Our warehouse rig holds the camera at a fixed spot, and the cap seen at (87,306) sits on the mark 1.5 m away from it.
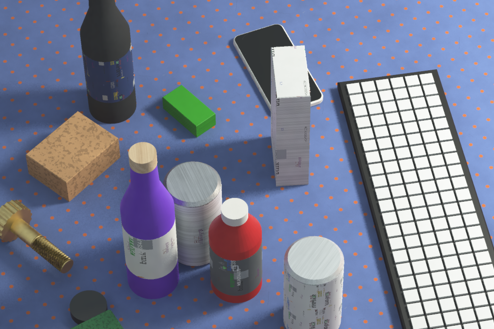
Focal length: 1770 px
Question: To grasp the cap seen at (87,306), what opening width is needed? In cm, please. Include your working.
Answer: Depth = 150.0 cm (your figure)
Edge pixels: (70, 312), (103, 296)
Apparent span = √((103 - 70)² + (312 - 296)²) = 37 px
Actual span = depth · apparent span / focal length = 150.0 · 37 / 1770 = 3.1 cm
